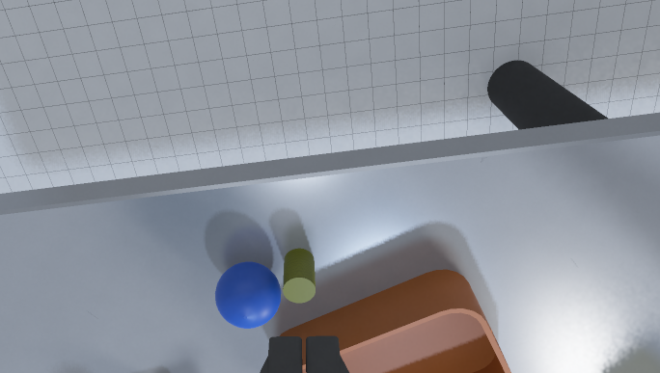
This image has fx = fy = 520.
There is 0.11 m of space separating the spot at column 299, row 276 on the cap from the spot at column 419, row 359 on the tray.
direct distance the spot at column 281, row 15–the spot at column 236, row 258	0.51 m
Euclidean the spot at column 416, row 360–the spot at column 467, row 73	0.53 m
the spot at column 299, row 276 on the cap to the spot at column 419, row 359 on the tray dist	0.11 m
